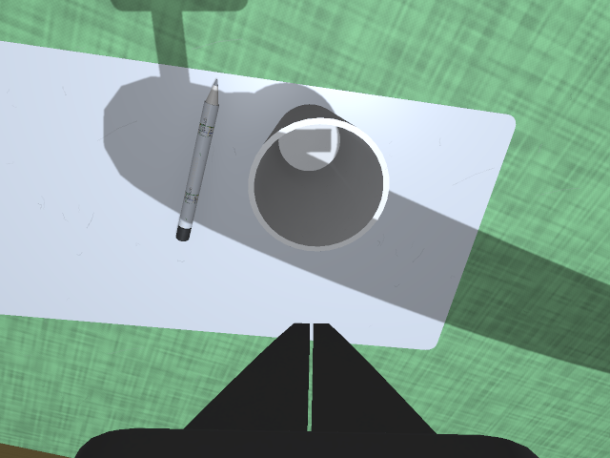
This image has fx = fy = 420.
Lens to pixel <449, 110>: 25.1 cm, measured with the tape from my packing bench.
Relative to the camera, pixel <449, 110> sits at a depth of 25.1 cm.
